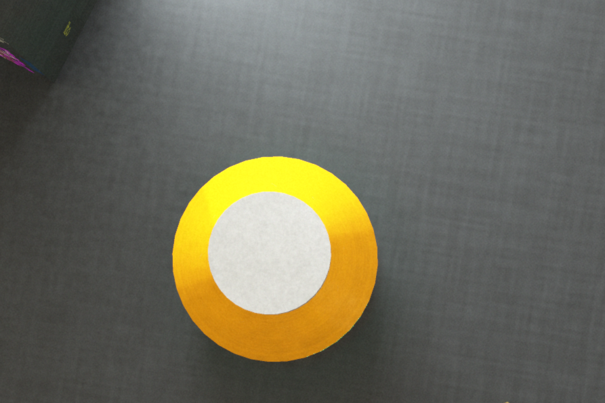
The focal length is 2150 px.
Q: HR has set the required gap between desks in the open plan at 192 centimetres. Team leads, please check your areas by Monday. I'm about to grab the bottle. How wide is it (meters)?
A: 0.054 m.
